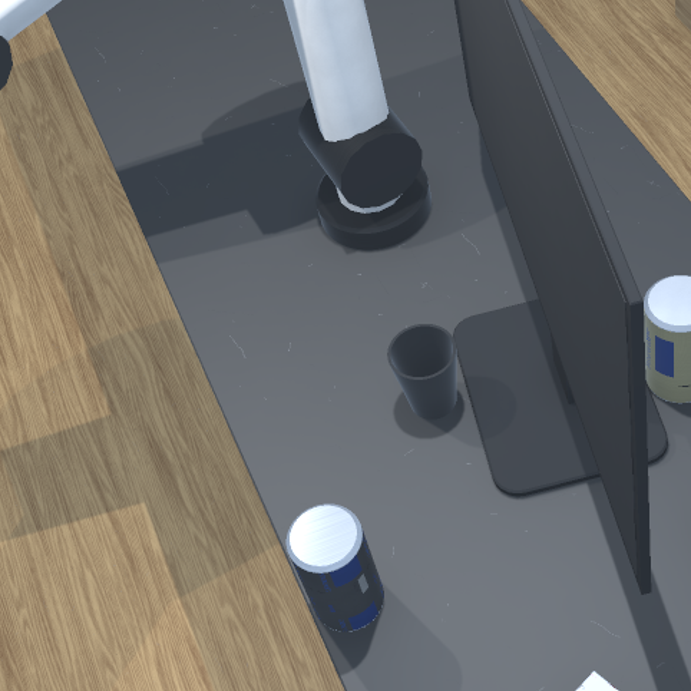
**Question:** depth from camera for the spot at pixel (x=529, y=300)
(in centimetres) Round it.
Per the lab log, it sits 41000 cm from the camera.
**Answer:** About 144 cm, going by the photo. Is 41000 cm a typo?

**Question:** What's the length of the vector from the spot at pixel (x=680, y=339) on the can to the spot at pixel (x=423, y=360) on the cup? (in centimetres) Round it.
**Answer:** Around 26 cm, point to point.

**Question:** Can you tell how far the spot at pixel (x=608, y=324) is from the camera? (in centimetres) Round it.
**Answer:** Roughly 89 cm from the viewpoint.

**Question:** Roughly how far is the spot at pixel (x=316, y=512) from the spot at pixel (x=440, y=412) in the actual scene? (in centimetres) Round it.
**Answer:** Roughly 22 cm.

